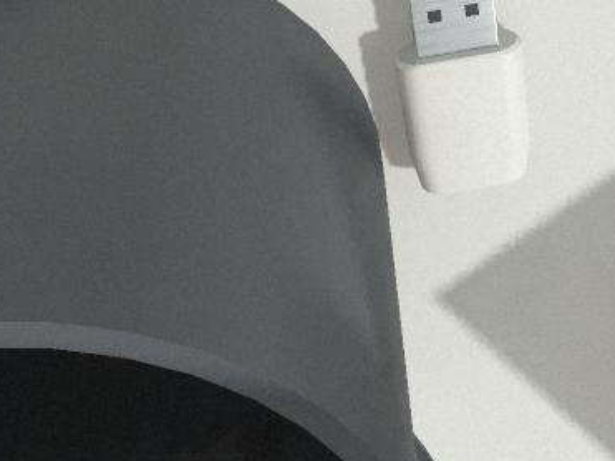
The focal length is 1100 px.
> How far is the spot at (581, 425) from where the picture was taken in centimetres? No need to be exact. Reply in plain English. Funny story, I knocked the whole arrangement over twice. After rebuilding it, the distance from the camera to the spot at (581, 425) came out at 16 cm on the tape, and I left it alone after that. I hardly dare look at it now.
The spot at (581, 425) has a depth from the camera of 16 cm.
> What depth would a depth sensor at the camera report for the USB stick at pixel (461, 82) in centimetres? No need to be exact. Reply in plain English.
Relative to the camera, the USB stick at pixel (461, 82) sits at a depth of 12 cm.
